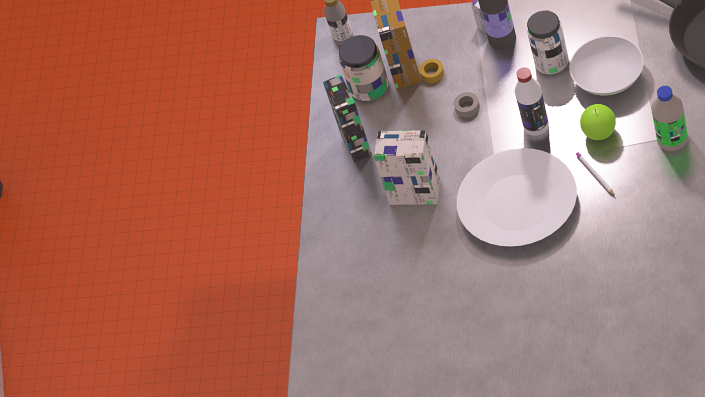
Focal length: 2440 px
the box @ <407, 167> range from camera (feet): 16
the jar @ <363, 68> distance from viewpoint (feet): 16.7
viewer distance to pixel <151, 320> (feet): 19.2
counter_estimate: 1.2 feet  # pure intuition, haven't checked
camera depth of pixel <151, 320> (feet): 19.2
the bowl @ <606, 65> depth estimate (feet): 16.7
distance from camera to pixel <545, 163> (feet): 16.3
